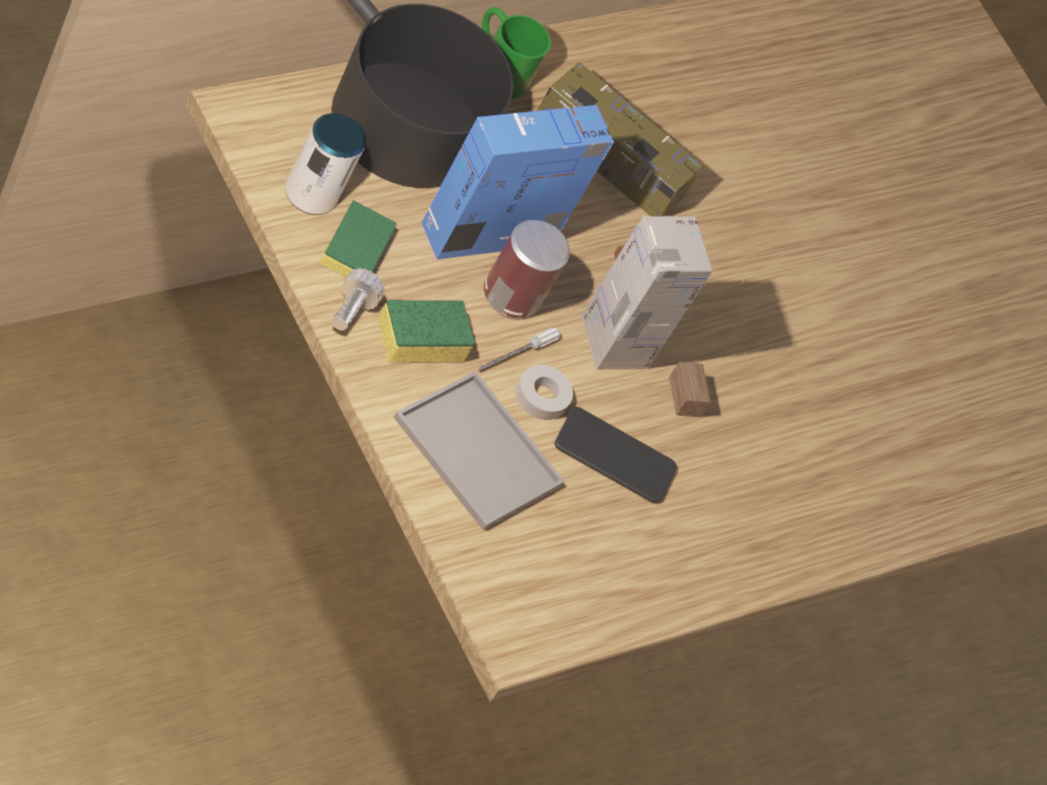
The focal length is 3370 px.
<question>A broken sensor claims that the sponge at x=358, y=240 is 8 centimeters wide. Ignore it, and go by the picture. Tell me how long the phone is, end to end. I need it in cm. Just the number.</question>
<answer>14</answer>
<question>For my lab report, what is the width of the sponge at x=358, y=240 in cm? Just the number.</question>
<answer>6</answer>
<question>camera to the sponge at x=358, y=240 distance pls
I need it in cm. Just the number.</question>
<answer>401</answer>
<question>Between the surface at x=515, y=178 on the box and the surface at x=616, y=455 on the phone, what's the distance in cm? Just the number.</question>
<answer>35</answer>
